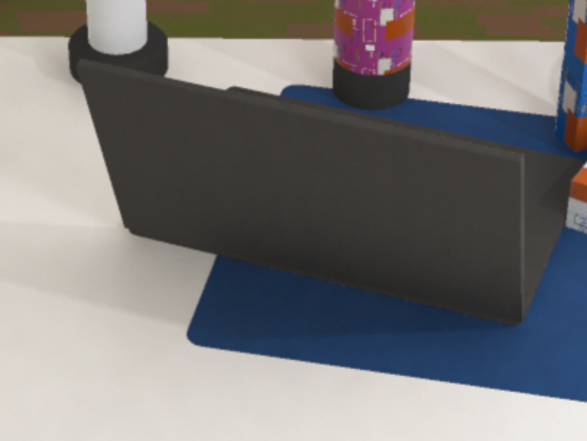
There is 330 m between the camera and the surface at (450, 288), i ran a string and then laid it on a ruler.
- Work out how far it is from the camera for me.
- Roughly 1.53 m. The 330 m figure must have the wrong number or unit.
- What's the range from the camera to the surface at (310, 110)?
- 1.4 m
